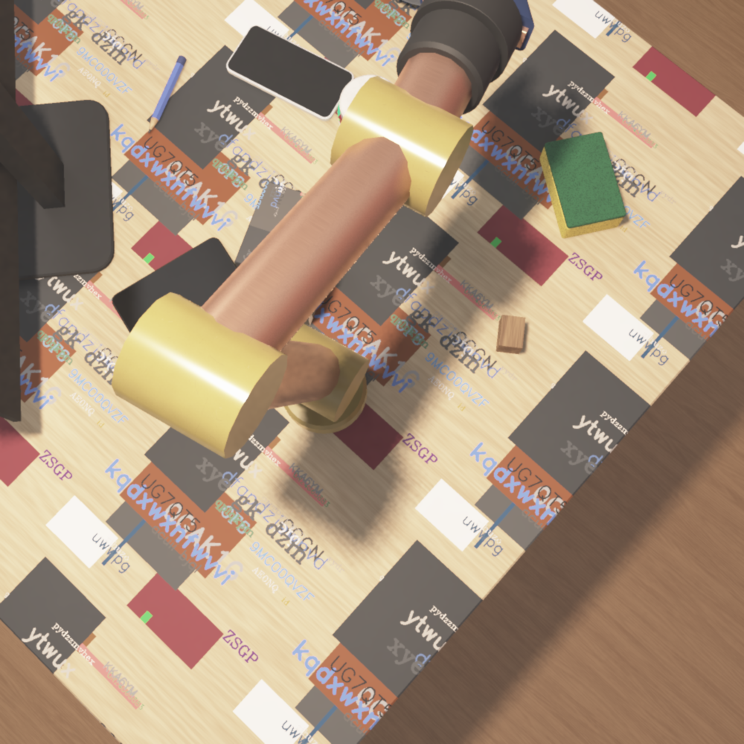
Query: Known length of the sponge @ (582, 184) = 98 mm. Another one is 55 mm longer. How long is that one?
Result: 153 mm
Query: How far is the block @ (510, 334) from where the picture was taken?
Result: ~899 mm
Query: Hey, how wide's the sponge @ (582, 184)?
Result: ~66 mm
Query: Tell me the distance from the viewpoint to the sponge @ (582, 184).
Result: ~922 mm
